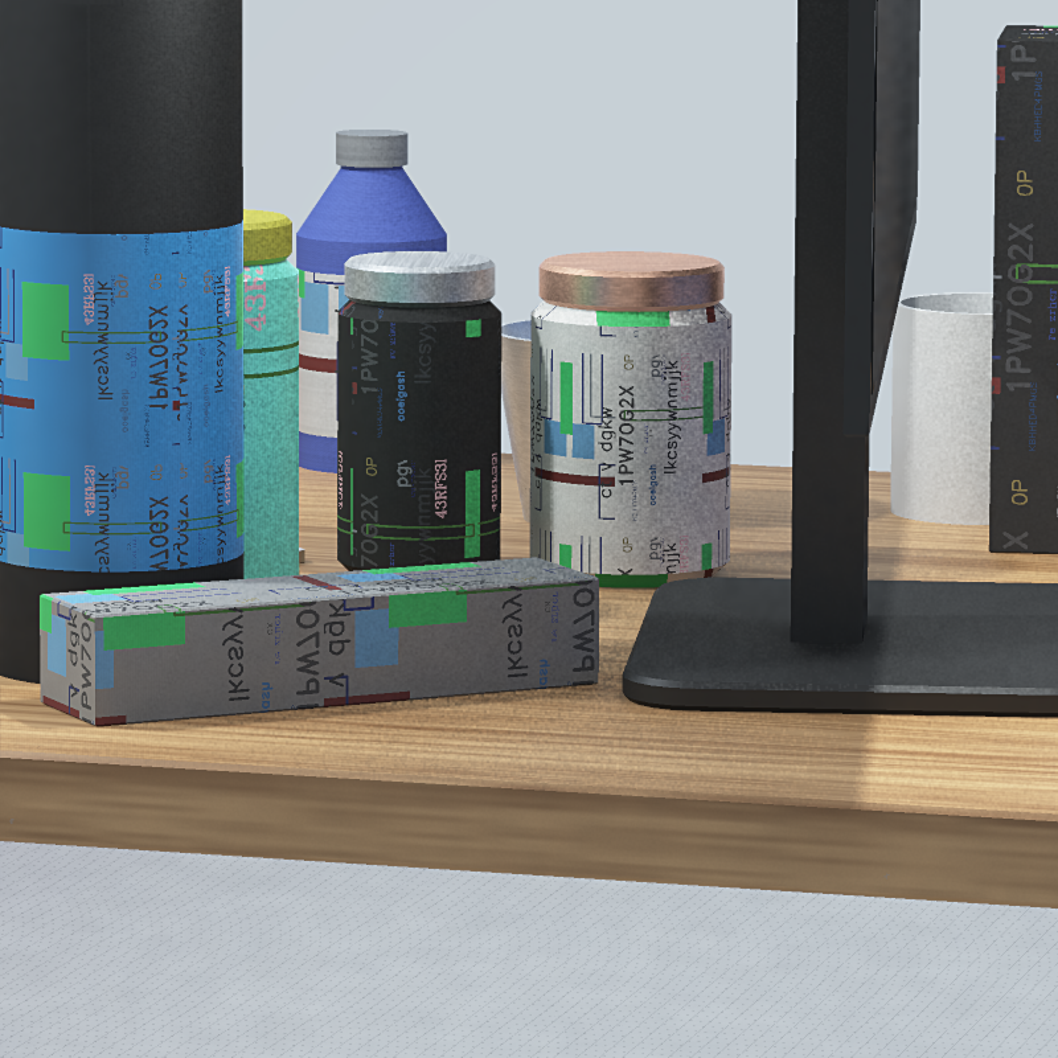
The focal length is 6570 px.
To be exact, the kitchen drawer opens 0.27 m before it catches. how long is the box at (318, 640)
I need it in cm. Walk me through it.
Depth ≈ 221.9 cm
Opposite edges: (39, 662), (597, 621)
Span in the image = √((597 - 39)² + (662 - 621)²) = 560 px
Actual span = depth × span in the image / focal length = 221.9 × 560 / 6570 = 18.9 cm
